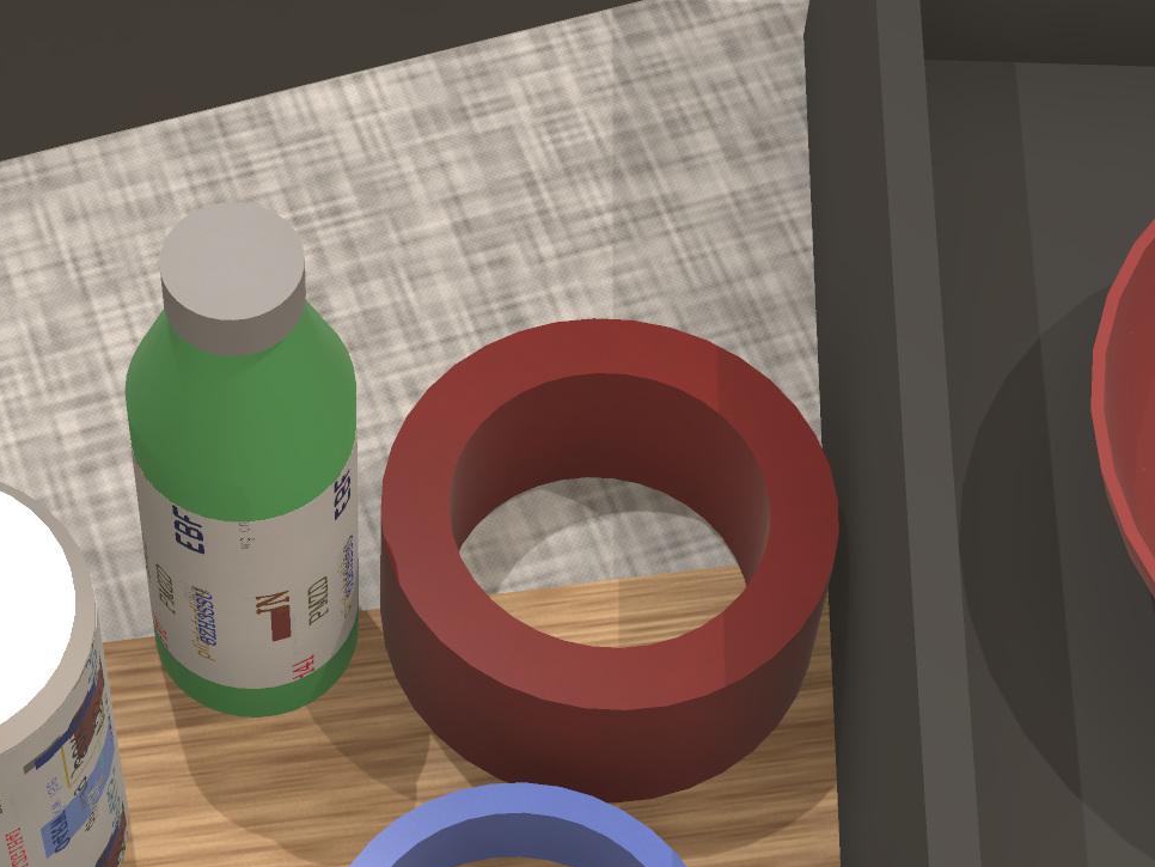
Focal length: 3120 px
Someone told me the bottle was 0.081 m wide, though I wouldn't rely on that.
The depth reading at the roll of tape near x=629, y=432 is 0.78 m.
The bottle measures 0.05 m across.
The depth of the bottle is 0.669 m.
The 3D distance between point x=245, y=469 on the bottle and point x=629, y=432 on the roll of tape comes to 0.143 m.
